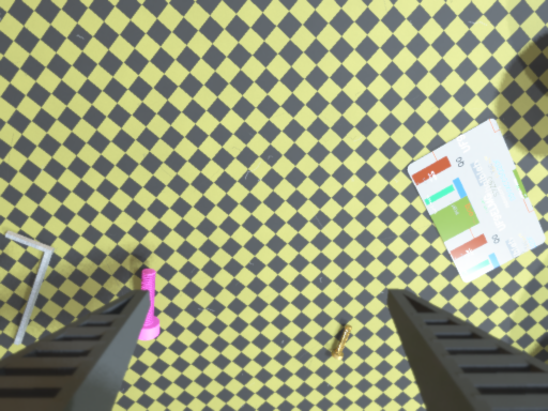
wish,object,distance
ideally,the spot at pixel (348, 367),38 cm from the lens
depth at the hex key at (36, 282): 24.5 cm
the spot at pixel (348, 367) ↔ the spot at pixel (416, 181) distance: 13 cm
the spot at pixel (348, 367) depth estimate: 27.5 cm
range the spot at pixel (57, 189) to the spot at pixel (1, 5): 9.5 cm
